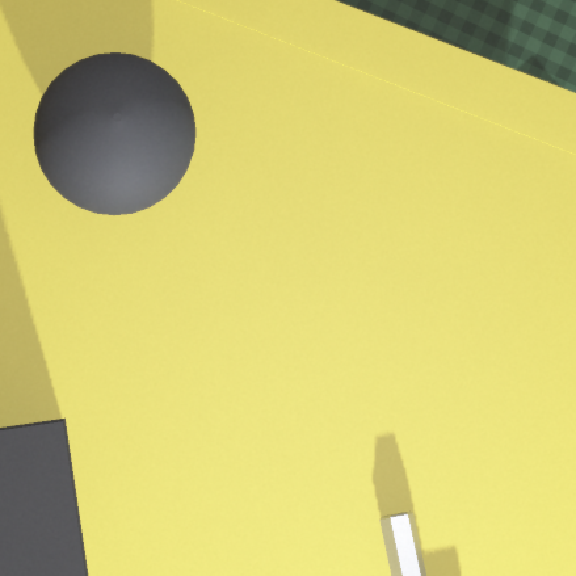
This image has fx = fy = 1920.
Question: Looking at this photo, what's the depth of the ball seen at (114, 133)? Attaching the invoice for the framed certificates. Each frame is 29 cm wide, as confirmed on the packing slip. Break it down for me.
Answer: Physical span ≈ 4.3 cm
Endpoints: (57, 190), (171, 76)
Span in pixels = sqrt((171 - 57)^2 + (190 - 76)^2) = 161 px
Depth = focal length * physical span / span in pixels = 1920 * 4.3 / 161 = 51.3 cm
